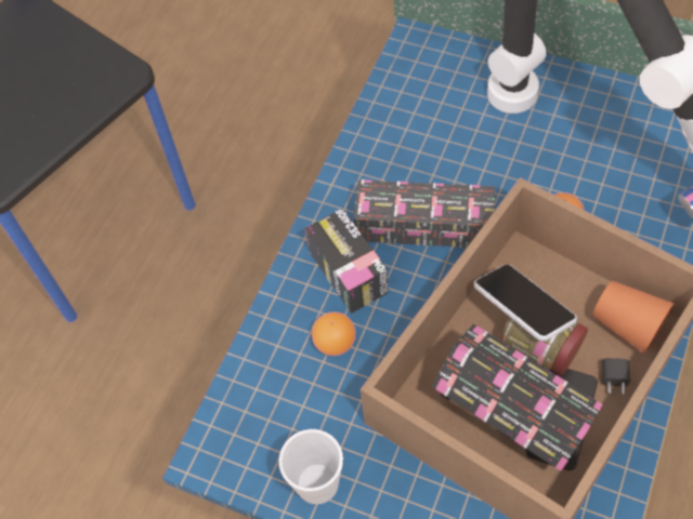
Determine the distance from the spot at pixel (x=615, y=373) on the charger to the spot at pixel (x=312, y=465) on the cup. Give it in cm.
43.5 centimetres
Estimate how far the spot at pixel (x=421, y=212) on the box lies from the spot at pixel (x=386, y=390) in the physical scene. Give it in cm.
28.9 centimetres
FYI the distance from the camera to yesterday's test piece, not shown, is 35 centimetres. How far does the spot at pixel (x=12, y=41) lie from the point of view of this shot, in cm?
196.3 centimetres
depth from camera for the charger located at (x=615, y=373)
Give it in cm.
131.9 centimetres
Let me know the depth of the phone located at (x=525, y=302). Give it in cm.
130.5 centimetres
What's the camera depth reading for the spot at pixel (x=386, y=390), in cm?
129.5 centimetres
